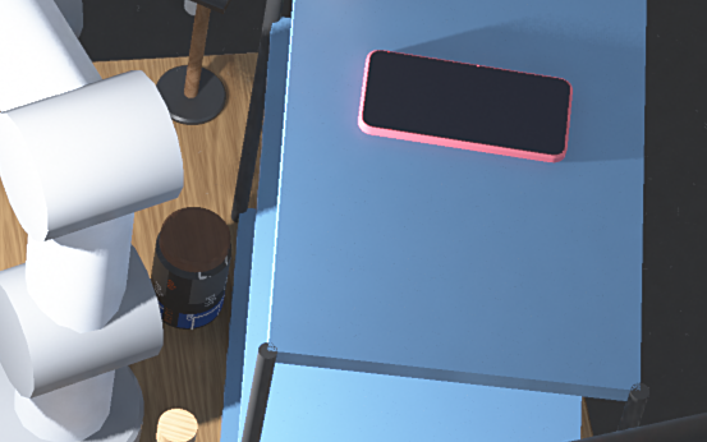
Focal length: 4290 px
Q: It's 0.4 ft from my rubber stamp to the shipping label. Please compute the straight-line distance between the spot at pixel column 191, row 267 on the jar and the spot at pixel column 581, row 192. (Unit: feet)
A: ~1.9 ft
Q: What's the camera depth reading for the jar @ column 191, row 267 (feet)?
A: Maybe 11.8 ft.
